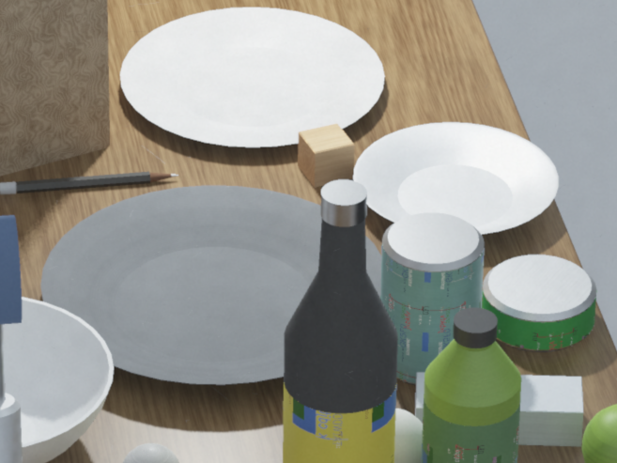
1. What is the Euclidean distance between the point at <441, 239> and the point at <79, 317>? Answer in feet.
0.9 ft
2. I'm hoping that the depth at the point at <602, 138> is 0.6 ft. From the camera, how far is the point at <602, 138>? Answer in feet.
14.7 ft
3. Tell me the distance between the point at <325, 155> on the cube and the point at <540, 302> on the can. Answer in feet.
0.9 ft
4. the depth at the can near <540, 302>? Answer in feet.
9.7 ft
